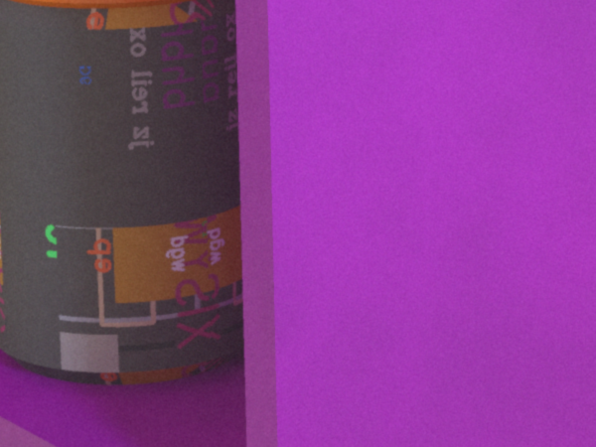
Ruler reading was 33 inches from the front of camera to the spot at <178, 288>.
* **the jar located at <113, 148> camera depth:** 32 inches
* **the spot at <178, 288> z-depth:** 33 inches
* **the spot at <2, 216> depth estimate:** 33 inches
